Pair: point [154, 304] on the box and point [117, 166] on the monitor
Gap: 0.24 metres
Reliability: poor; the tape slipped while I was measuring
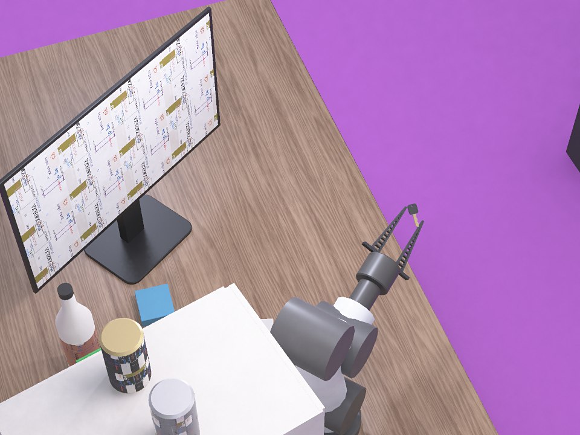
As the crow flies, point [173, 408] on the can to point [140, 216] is 1.09 metres.
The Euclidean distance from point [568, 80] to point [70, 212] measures 2.4 metres.
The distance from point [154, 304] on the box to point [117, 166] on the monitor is 0.33 metres.
